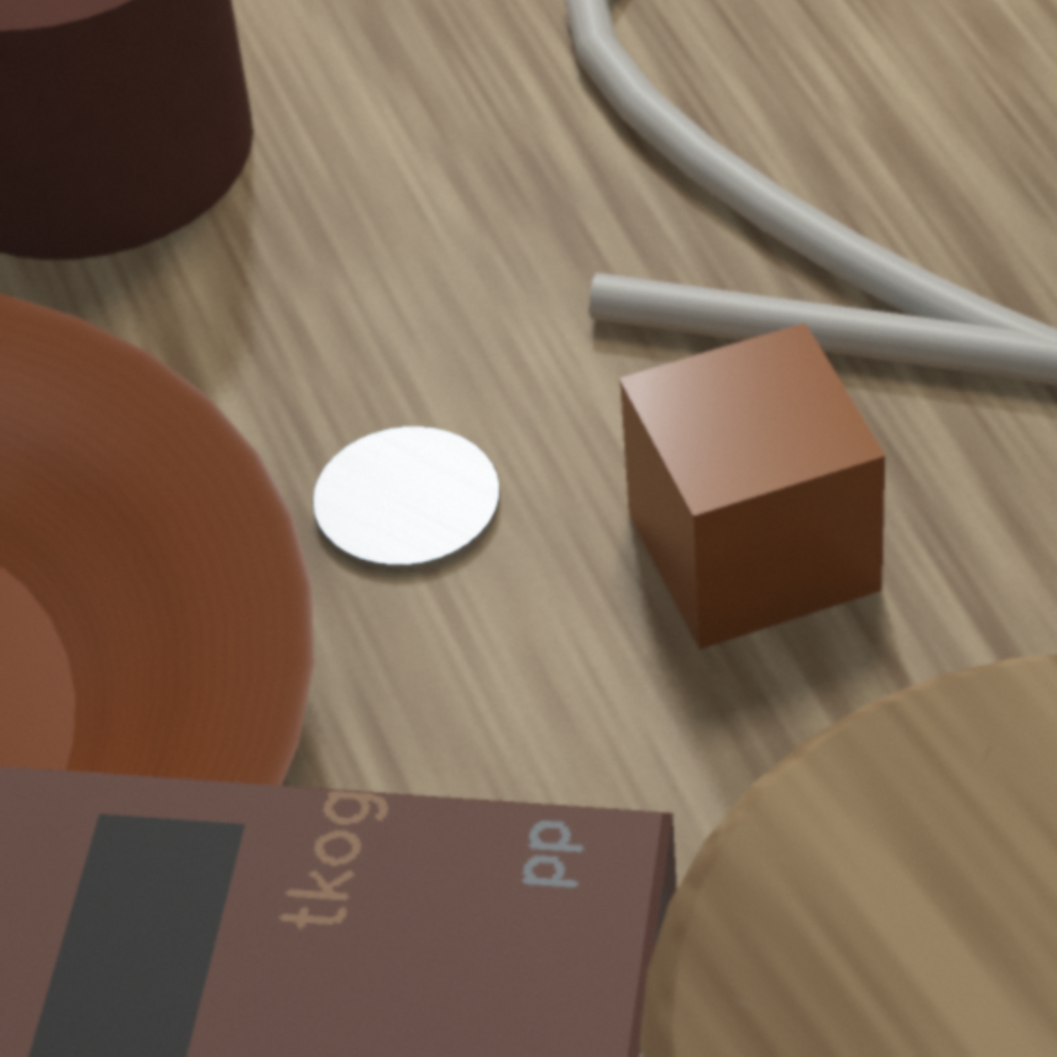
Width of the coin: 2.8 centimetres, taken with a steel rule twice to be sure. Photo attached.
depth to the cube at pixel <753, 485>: 43.8 centimetres.
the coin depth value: 47.5 centimetres.
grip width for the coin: 2.8 centimetres.
